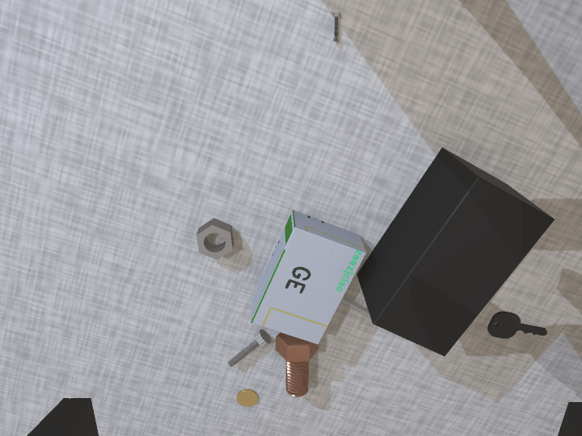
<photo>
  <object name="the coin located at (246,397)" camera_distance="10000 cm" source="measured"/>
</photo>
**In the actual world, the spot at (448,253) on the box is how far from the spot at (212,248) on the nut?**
Approx. 17.4 cm.

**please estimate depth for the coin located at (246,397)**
10000 cm can't be right. It looks like about 44.6 cm.

